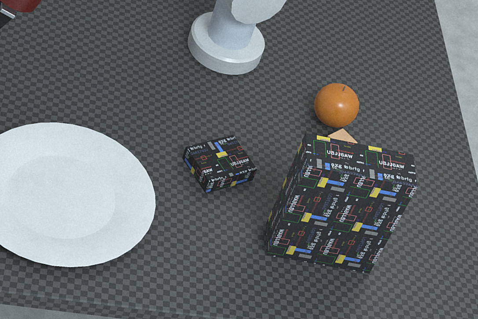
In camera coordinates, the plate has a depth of 1.6 metres.
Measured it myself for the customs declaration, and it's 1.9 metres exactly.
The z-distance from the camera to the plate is 1.9 metres.
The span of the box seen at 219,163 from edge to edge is 0.1 metres.
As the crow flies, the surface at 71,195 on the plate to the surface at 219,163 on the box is 0.3 metres.
